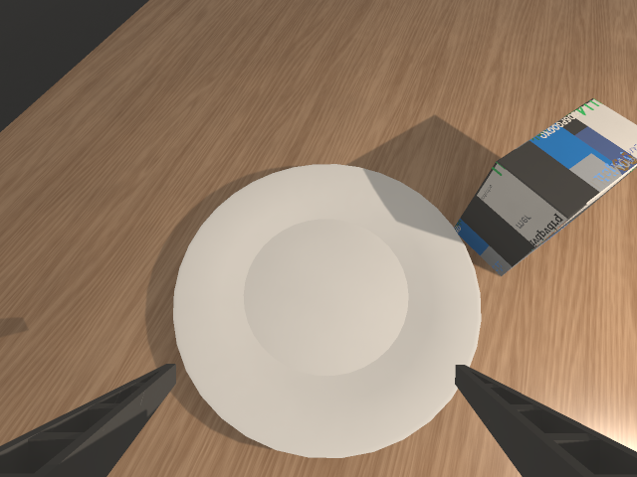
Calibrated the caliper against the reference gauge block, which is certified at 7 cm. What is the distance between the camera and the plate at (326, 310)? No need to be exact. The depth is 29 cm.
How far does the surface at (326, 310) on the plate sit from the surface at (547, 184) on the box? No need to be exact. About 18 cm.
